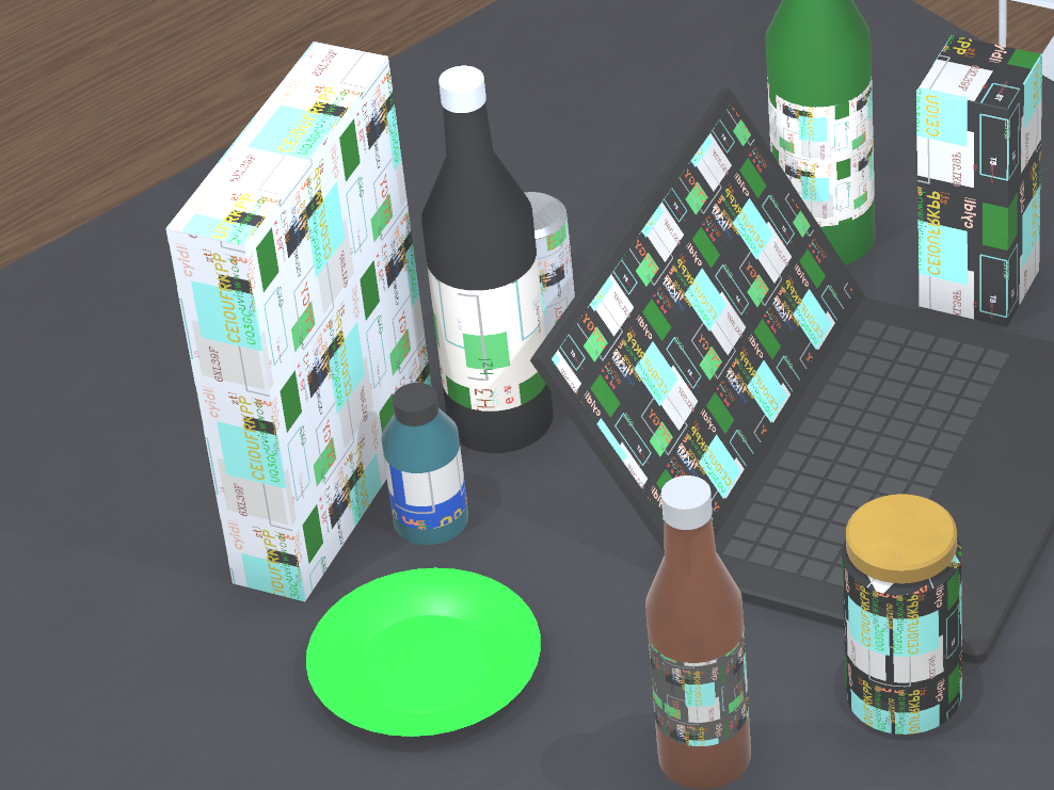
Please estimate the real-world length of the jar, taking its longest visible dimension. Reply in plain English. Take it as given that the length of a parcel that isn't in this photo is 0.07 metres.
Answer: 0.16 metres end to end.
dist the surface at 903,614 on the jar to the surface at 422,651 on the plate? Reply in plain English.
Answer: Roughly 0.35 metres.
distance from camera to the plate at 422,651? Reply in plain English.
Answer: Estimated at 2.38 metres.
